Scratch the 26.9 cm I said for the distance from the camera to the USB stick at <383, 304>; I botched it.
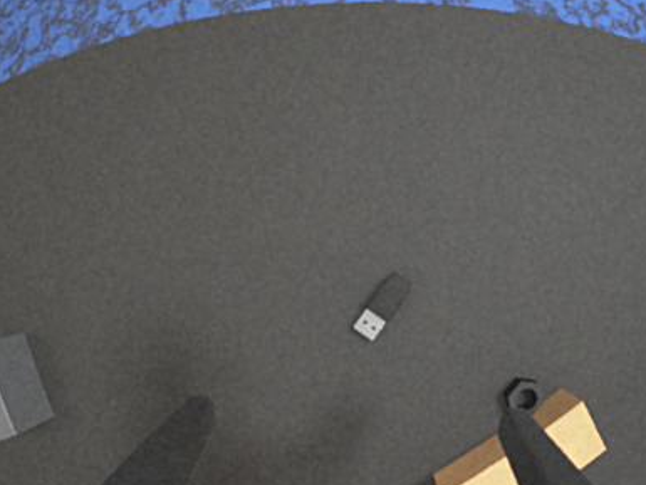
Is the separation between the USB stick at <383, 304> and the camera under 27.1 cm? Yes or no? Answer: Yes
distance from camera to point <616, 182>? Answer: 19.6 cm
